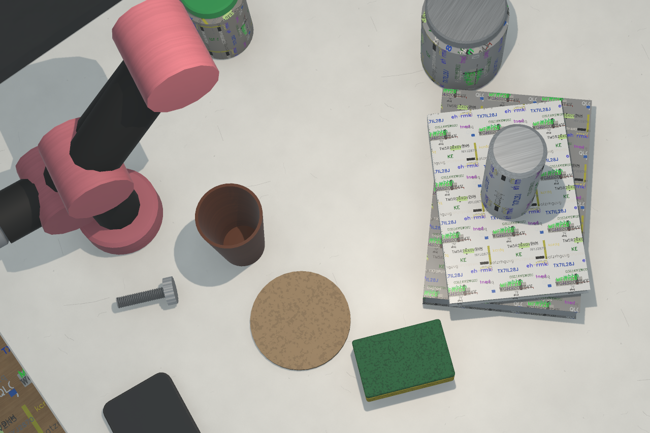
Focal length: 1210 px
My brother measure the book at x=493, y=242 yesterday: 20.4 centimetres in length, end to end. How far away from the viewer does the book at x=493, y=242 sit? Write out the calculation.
Physical span = 20.4 cm (given)
Opposite edges: (497, 107), (520, 299)
Span in the image = sqrt((520 - 497)**2 + (299 - 107)**2) = 193 px
Depth = focal length * physical span / span in the image = 1210 * 20.4 / 193 = 127.9 cm
